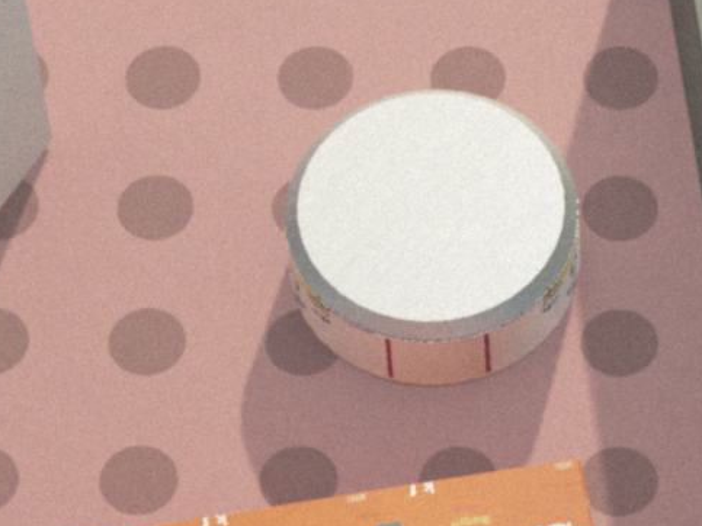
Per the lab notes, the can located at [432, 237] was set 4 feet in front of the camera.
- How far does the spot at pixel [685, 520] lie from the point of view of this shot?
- About 4 feet.
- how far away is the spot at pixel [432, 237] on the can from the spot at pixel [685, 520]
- About 0.3 feet.
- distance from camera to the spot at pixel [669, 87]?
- About 4.2 feet.
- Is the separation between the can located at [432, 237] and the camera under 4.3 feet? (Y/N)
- Y.
